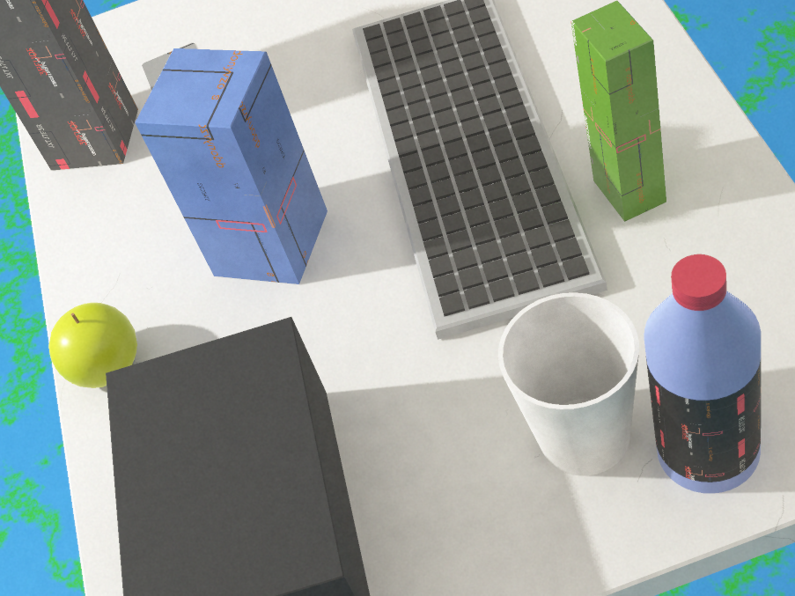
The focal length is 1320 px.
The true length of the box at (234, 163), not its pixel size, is 19.7 cm.
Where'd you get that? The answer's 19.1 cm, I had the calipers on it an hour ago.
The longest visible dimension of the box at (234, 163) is 19.1 cm.
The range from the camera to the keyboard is 102.6 cm.
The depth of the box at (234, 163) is 90.4 cm.
